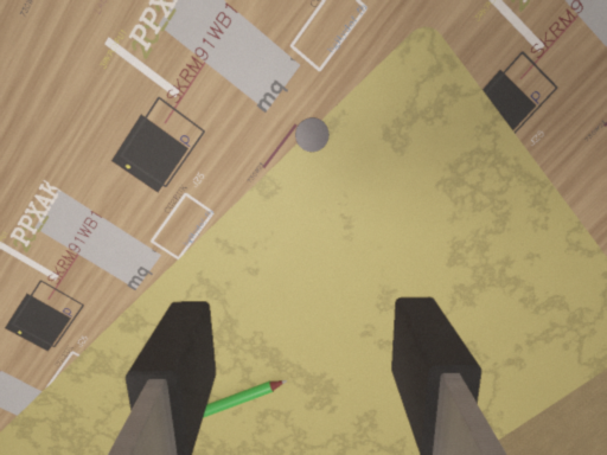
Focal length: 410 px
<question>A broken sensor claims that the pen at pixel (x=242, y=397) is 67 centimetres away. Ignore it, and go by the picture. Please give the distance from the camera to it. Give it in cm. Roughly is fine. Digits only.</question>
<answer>36</answer>
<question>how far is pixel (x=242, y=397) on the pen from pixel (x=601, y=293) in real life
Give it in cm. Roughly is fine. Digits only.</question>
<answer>32</answer>
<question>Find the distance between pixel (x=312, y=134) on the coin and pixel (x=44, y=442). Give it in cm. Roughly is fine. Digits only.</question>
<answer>37</answer>
